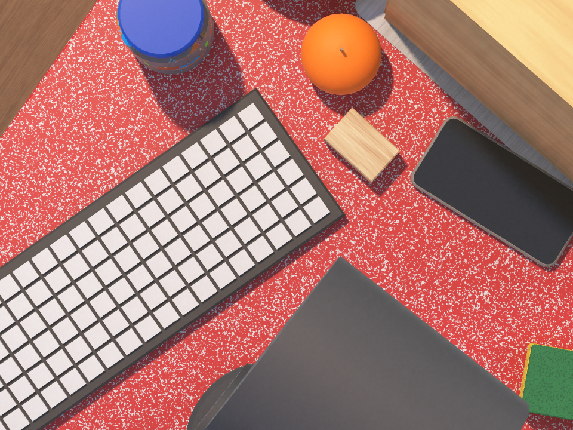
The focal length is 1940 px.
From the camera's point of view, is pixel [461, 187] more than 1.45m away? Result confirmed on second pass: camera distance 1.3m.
No

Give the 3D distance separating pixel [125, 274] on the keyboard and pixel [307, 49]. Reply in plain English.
As the crow flies, pixel [125, 274] on the keyboard to pixel [307, 49] is 0.19m.

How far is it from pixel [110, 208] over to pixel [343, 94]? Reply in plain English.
A string stretched from pixel [110, 208] to pixel [343, 94] would measure 0.17m.

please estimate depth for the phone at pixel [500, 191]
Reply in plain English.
The distance between the lens and the phone at pixel [500, 191] is 1.3m.

